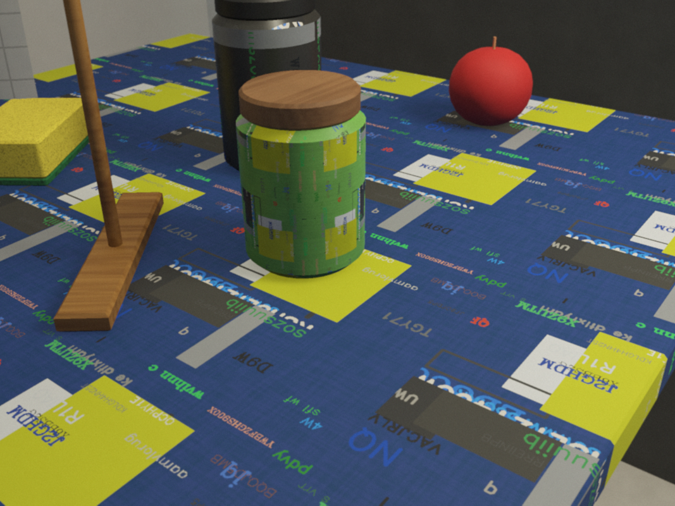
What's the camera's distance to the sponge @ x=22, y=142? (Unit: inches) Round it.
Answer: 22 inches
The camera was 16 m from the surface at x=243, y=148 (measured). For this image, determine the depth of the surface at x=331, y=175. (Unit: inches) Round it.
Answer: 16 inches
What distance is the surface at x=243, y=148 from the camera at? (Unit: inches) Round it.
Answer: It looks closer to 16 inches, so I'd double-check that 16 m.
